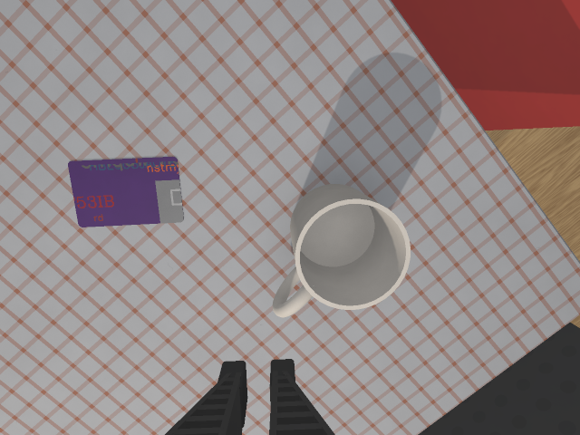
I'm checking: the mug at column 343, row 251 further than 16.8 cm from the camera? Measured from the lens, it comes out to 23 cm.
Yes
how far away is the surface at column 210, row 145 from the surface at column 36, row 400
21.7 cm
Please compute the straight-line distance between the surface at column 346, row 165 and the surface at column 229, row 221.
8.2 cm
